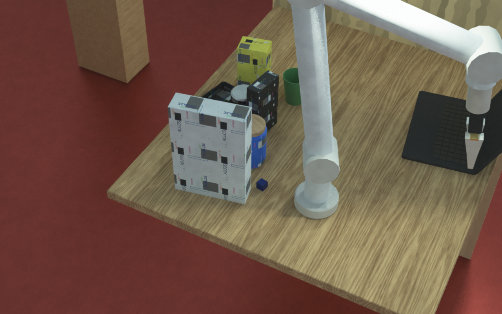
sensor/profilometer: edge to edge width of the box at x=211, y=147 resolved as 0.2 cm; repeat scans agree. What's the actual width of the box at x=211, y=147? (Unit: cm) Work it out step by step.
0.2 cm can't be right, so I'll go by the picture.
Distance ≈ 184.7 cm
Opposite edges: (171, 147), (251, 148)
Size in pixels = √((251 - 171)² + (148 - 147)²) = 80 px
Focal length ≈ 740 px
Real size = distance · size in pixels / focal length = 184.7 · 80 / 740 = 20.0 cm
